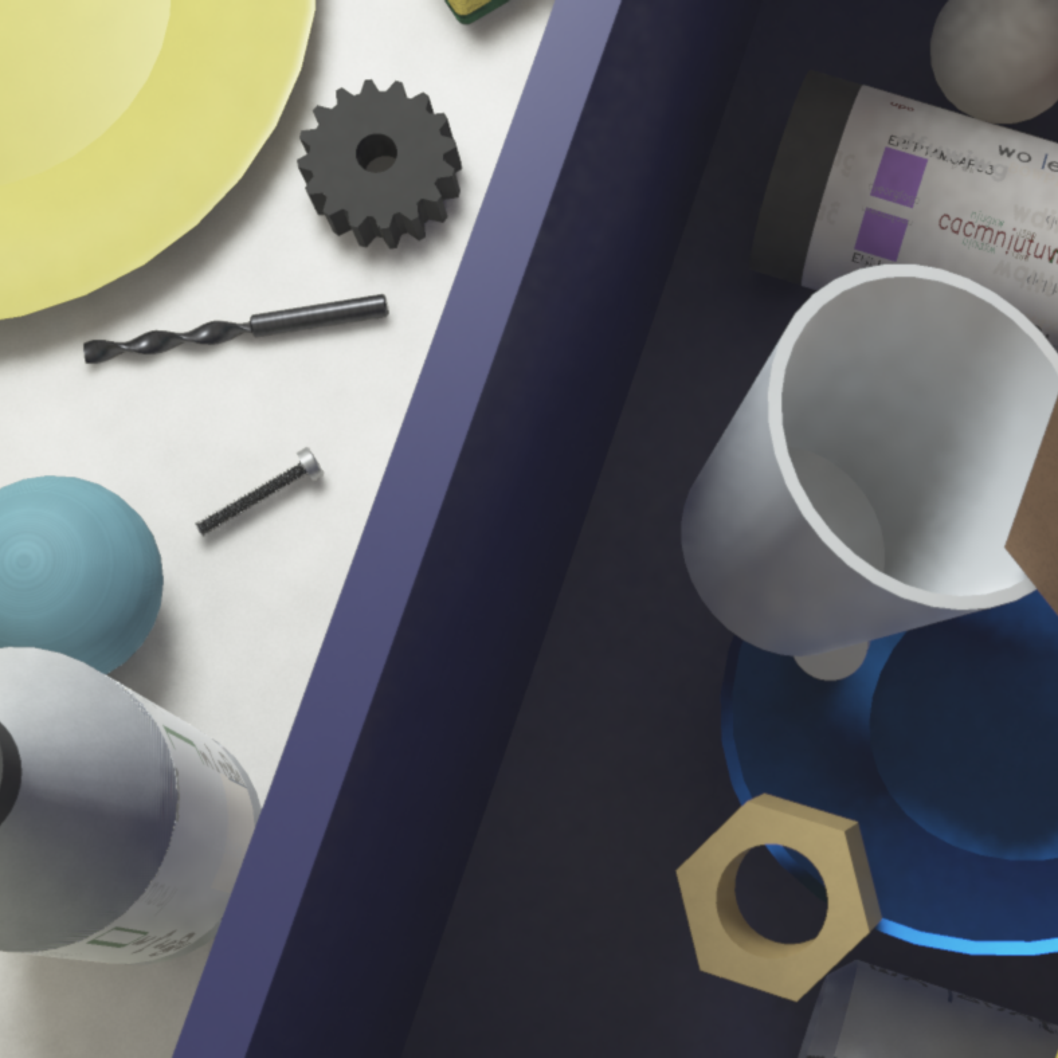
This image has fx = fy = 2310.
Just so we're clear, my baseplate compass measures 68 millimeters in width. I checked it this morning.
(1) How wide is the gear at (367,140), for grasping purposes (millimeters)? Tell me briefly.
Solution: Looks like 44 millimeters.
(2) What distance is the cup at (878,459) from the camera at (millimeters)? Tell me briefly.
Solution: Looks like 560 millimeters.
